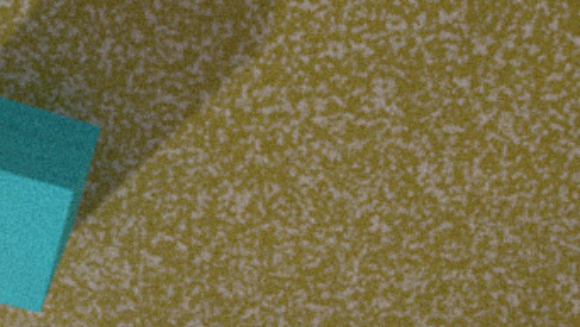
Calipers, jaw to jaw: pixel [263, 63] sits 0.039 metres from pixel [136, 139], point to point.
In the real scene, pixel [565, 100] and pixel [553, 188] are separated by 0.026 metres, point to point.
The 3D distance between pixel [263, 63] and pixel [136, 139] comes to 0.039 metres.
